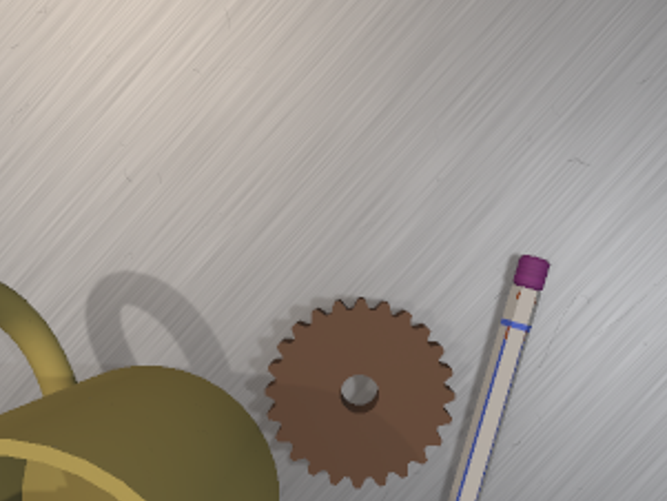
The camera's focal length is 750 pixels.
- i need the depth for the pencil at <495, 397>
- 22.1 centimetres
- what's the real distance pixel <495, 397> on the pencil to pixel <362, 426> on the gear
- 4.1 centimetres
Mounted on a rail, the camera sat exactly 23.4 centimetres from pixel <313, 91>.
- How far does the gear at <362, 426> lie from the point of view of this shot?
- 21.6 centimetres
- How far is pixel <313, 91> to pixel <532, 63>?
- 6.7 centimetres
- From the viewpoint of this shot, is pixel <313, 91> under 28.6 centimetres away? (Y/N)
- Y
